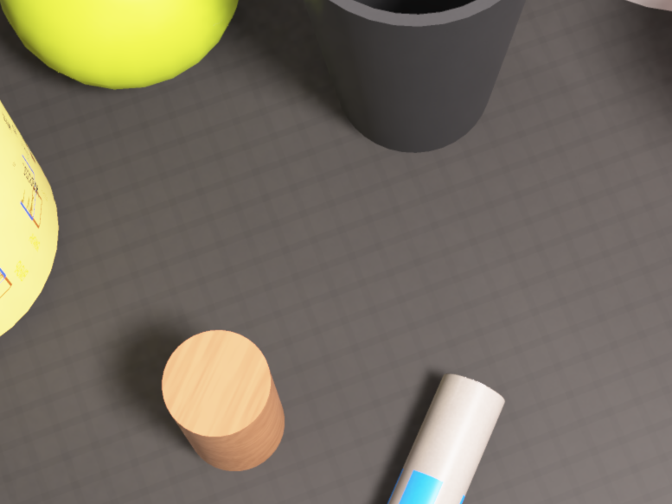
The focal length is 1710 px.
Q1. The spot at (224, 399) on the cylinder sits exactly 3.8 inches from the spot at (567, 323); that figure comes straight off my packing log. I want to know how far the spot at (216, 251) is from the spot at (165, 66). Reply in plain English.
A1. I get 2 inches.

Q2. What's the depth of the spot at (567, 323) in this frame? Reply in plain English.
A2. The depth is 16.8 inches.

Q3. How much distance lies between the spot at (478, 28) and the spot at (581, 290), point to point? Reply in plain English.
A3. I get 3.9 inches.

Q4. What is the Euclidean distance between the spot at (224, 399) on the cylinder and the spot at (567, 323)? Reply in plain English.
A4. It comes to 3.8 inches.

